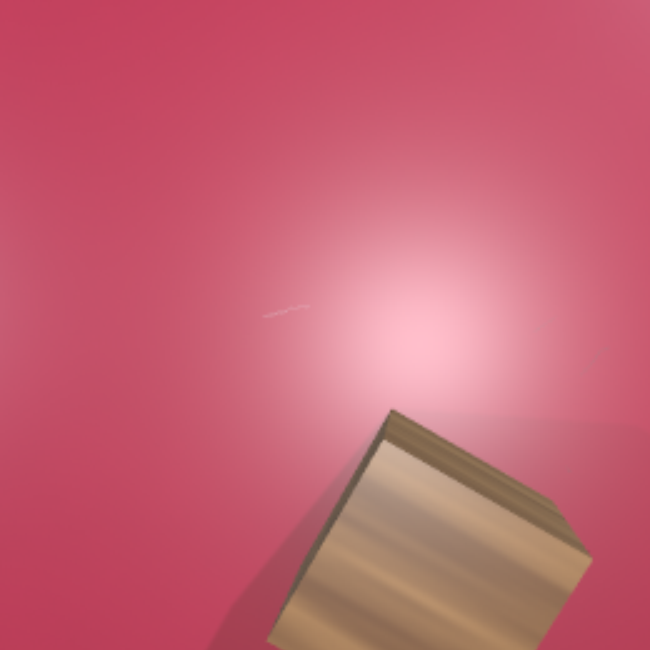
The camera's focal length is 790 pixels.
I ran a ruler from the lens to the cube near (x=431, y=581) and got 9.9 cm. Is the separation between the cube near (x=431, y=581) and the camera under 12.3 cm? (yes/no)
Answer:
yes
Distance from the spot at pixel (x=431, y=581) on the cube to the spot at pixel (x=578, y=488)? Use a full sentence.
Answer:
Going straight from the spot at pixel (x=431, y=581) on the cube to the spot at pixel (x=578, y=488) covers 4 cm.
